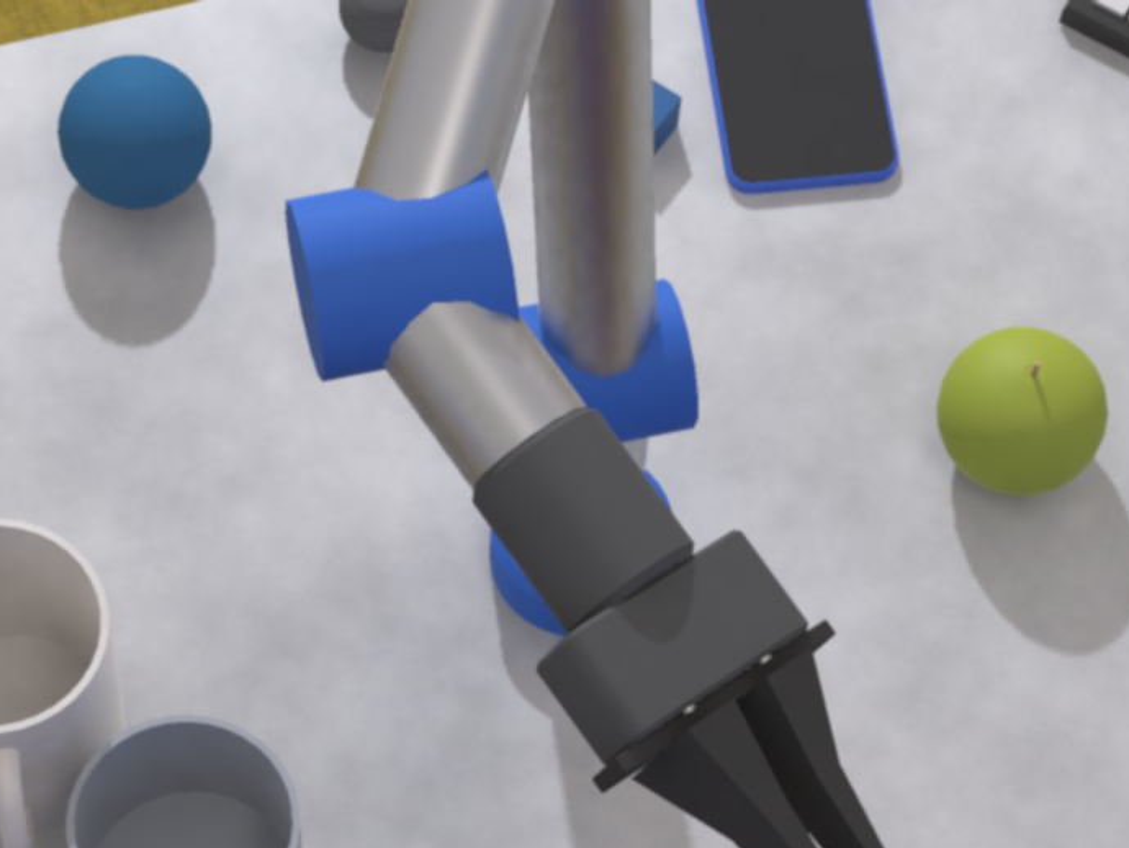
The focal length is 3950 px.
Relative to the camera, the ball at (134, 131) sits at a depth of 1.68 meters.
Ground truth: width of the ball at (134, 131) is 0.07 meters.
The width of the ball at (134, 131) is 0.07 meters.
